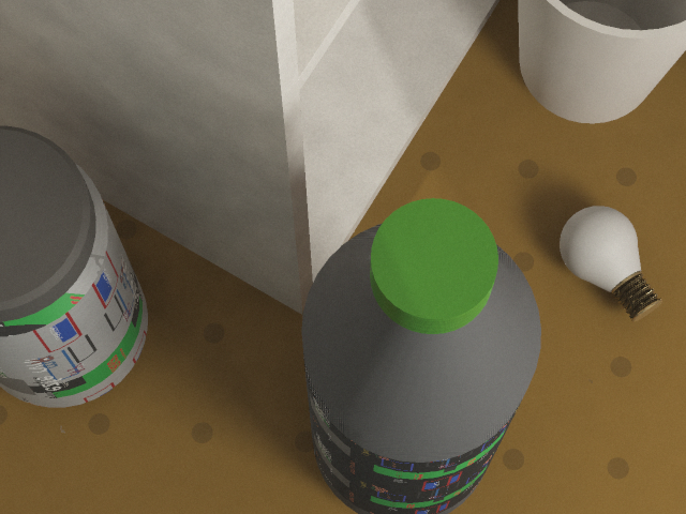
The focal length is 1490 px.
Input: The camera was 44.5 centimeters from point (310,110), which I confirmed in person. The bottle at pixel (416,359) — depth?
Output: Roughly 28.6 centimeters
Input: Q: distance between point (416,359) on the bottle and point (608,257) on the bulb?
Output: Roughly 14.5 centimeters
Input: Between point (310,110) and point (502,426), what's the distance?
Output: Roughly 15.4 centimeters
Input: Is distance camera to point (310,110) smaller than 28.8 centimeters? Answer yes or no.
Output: No
